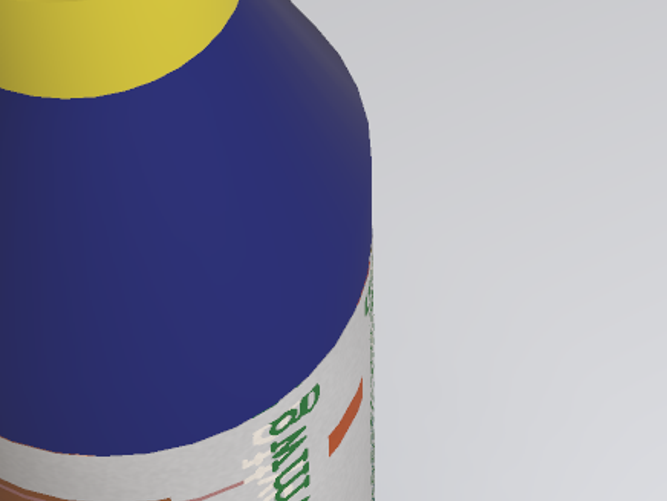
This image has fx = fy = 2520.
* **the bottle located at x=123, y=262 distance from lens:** 0.227 metres
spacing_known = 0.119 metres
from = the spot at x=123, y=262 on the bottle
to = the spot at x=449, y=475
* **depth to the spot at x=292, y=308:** 0.237 metres
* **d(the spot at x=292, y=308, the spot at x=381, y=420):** 0.106 metres
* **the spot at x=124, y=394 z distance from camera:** 0.235 metres
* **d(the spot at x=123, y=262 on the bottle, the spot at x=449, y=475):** 0.119 metres
